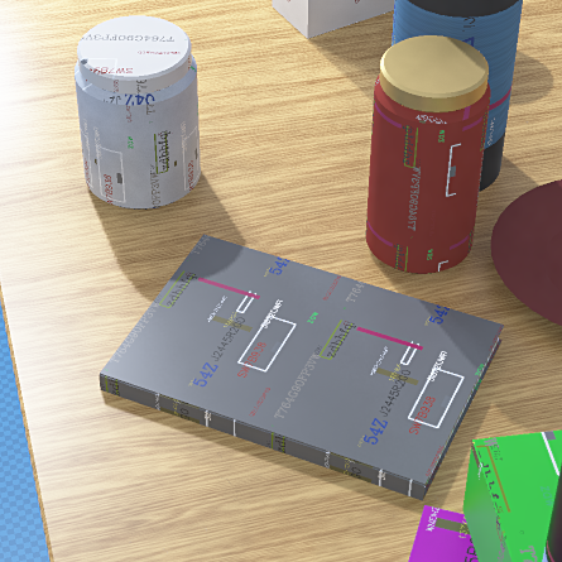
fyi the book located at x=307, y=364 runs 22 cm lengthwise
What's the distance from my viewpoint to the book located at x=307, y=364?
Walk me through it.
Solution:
Actual size ≈ 22.0 cm (from the question)
Opposite edges: (151, 305), (465, 413)
Apparent size = sqrt((465 - 151)^2 + (413 - 305)^2) = 332 px
Focal length ≈ 1540 px
Depth = focal length * actual size / apparent size = 1540 * 22.0 / 332 = 102.0 cm
